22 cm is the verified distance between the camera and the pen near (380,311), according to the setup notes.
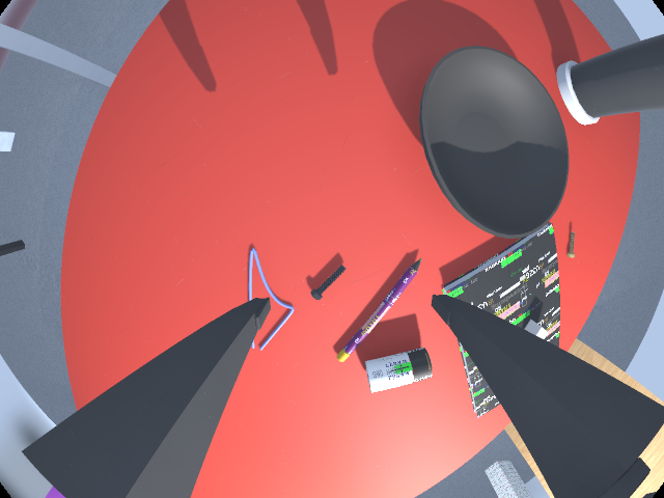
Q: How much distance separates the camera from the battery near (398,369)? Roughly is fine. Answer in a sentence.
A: The camera is 21 cm from the battery near (398,369).
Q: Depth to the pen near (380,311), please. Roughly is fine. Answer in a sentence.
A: It's 22 cm away.
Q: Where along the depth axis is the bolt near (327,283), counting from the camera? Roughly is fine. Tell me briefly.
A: 22 cm from the camera.
